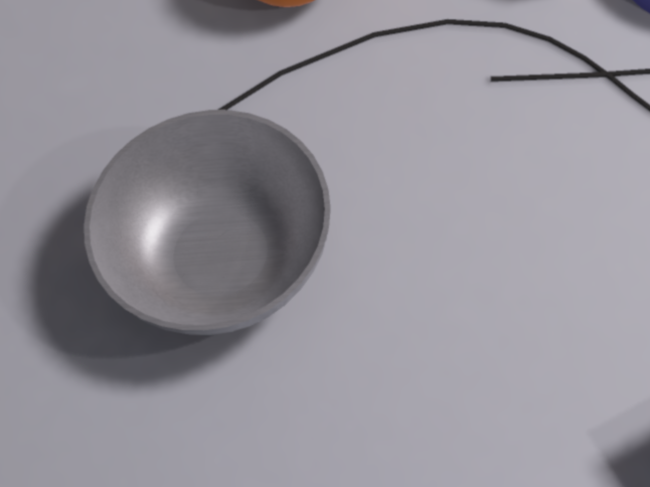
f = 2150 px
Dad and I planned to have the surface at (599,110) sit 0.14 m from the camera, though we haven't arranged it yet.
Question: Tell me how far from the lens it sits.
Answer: ~1.161 m

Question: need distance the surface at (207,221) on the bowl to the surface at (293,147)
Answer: ~0.066 m

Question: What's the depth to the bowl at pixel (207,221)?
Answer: ~1.156 m

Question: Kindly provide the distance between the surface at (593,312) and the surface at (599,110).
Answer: ~0.121 m

